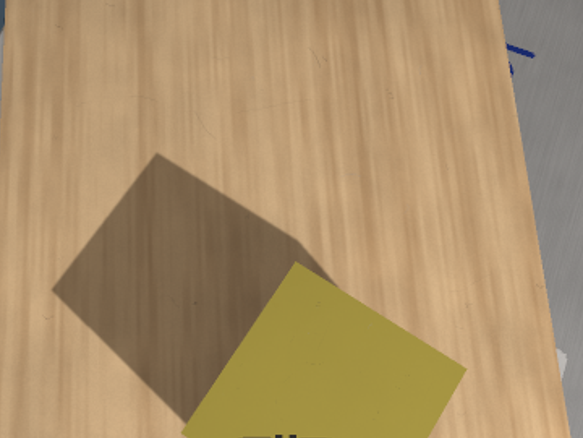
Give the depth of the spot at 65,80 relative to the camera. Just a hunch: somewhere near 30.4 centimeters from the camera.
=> 31.5 centimeters
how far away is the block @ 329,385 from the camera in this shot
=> 21.3 centimeters
